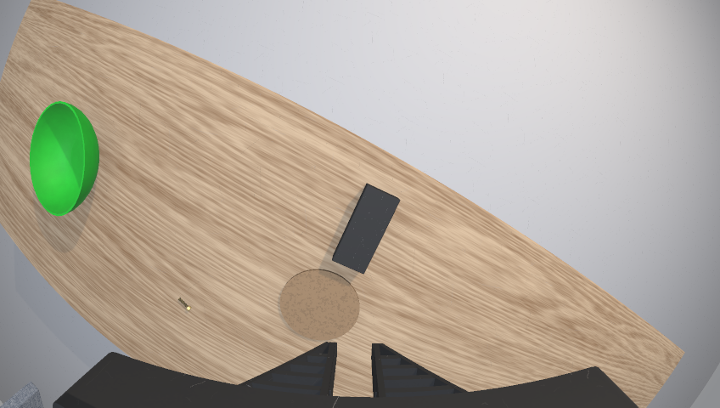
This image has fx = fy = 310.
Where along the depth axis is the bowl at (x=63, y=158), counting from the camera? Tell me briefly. 324 mm, roughly.
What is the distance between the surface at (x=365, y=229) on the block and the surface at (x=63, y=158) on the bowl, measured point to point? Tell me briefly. It's about 488 mm.
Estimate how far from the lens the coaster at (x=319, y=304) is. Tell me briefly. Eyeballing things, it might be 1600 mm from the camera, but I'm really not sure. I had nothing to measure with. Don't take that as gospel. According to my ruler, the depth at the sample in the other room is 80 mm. It's roughly 366 mm from the lens.
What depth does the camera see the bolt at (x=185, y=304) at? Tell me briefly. Its depth is about 365 mm.
